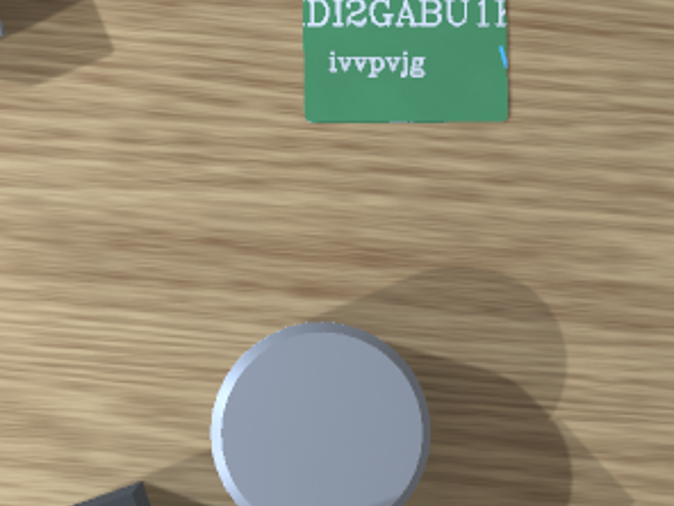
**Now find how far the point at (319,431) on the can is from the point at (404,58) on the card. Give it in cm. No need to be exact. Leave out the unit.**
16

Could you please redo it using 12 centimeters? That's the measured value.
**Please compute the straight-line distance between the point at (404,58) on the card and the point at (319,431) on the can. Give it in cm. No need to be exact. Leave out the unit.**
12

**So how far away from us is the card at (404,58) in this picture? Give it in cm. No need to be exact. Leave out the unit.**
30

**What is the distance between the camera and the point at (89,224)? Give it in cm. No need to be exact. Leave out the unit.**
28

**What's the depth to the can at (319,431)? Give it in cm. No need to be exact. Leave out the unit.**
26

